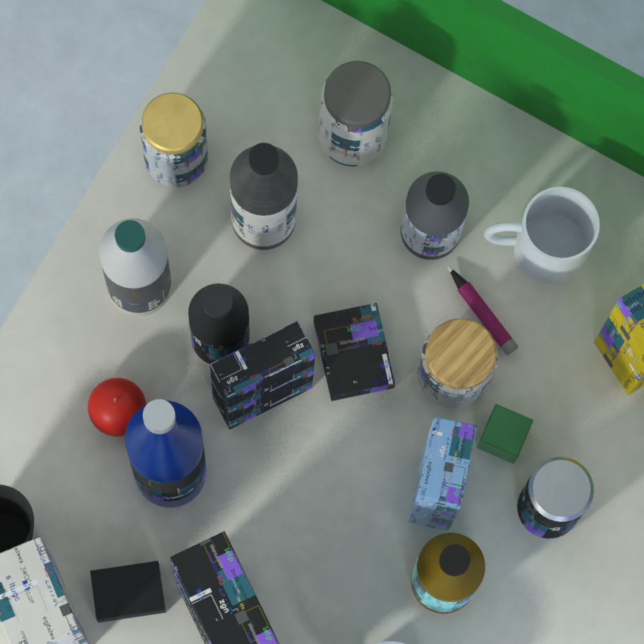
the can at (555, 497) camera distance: 8.1 feet
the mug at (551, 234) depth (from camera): 8.7 feet
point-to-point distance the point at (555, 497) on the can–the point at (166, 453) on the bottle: 1.3 feet
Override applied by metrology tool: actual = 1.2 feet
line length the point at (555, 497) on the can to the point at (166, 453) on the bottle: 1.2 feet
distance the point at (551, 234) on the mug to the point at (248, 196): 1.1 feet
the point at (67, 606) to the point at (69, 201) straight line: 3.9 feet
